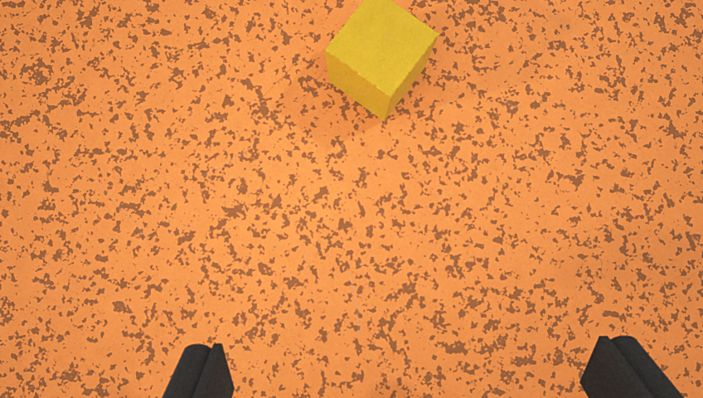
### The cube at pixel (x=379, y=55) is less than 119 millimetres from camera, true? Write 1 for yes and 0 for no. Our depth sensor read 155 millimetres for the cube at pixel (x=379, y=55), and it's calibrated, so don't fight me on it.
0

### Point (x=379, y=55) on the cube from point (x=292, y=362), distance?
144 millimetres

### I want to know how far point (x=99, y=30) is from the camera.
192 millimetres

